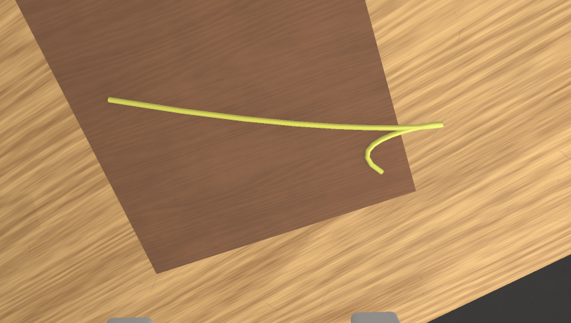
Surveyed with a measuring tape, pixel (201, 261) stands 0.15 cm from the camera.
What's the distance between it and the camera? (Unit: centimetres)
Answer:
It looks closer to 40.8 cm, so I'd double-check that 0.15 cm.
